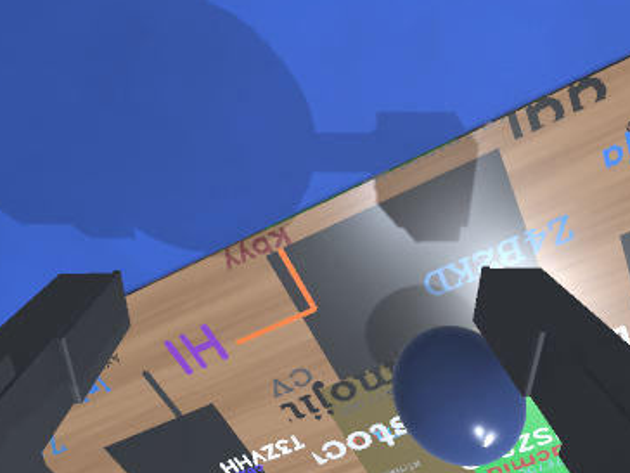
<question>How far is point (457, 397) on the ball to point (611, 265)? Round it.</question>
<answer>Around 8cm.</answer>
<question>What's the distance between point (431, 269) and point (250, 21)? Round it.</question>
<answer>Around 10cm.</answer>
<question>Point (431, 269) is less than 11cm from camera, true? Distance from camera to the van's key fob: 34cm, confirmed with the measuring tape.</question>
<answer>Nope.</answer>
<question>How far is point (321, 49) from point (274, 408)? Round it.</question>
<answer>Around 14cm.</answer>
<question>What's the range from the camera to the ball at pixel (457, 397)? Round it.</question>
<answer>Around 12cm.</answer>
